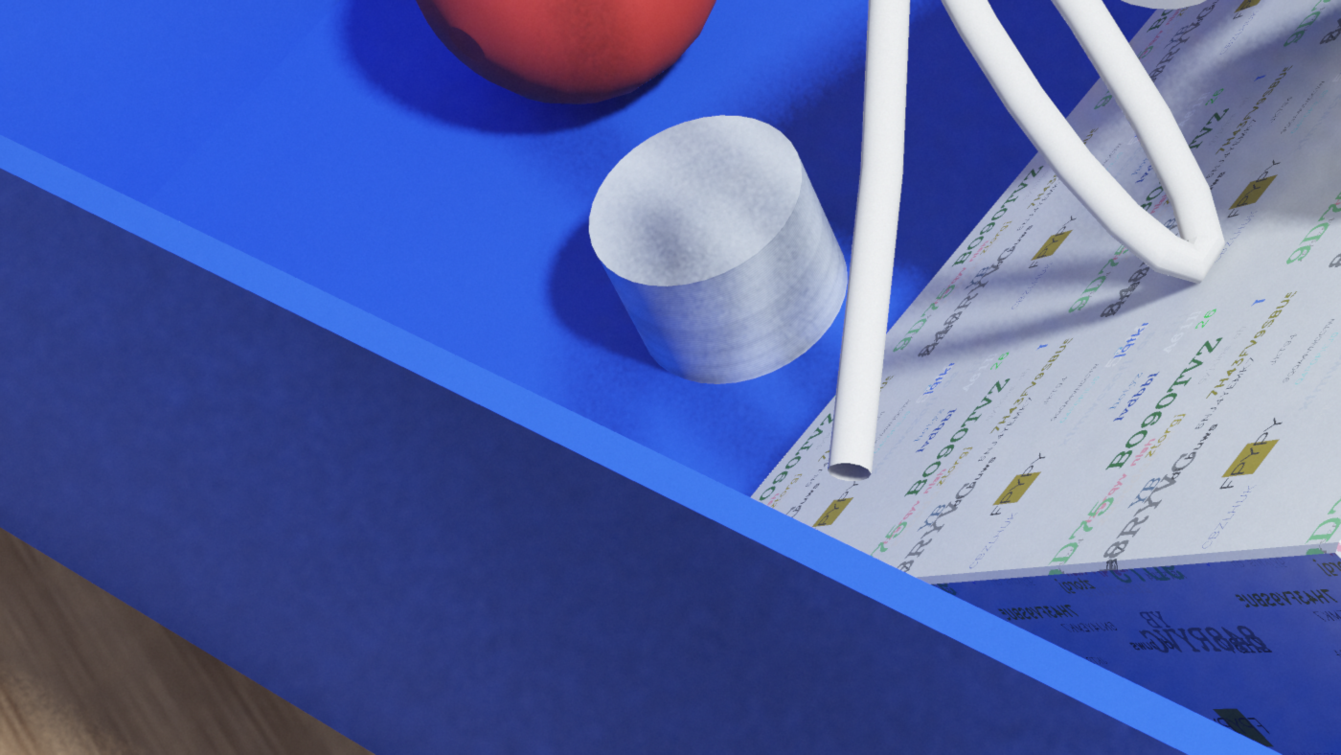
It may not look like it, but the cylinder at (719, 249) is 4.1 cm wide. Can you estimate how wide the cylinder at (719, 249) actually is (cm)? 4.1 cm
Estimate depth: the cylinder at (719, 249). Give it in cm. ~60.3 cm
